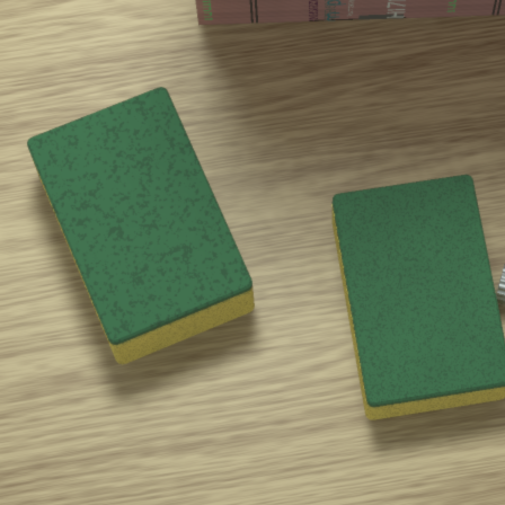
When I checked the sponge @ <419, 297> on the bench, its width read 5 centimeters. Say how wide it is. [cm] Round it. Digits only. 5
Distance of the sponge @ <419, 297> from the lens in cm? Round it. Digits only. 65
